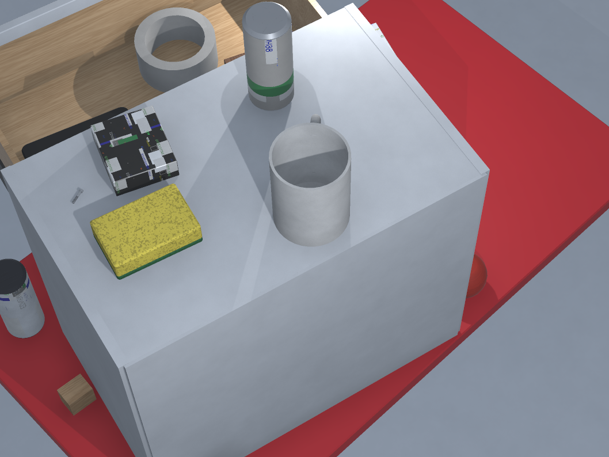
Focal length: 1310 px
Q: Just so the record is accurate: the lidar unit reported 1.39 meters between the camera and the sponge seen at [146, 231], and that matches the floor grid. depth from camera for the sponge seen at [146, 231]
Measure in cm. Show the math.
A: Distance from the camera = 139.0 cm (from the question)
There's nothing to calculate: the depth is 139.0 cm.
